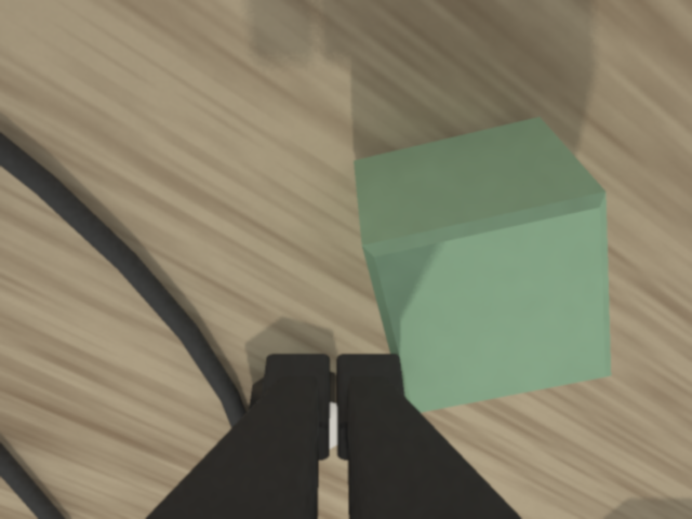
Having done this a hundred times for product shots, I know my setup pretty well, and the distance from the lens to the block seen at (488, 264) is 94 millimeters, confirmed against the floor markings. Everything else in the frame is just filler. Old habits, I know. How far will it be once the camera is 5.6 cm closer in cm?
3.8 cm.
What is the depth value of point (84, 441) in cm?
Approx. 16 cm.
